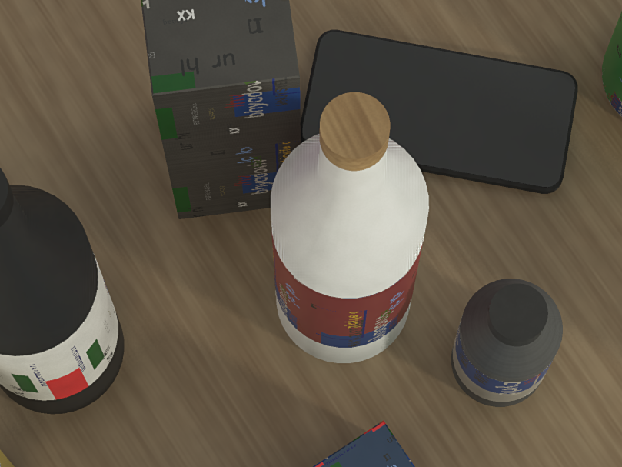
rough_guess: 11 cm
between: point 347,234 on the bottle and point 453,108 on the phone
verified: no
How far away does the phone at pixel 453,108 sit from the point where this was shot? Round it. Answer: about 118 cm
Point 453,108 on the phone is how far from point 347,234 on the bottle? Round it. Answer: about 26 cm
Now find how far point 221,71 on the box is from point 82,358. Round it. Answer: about 18 cm
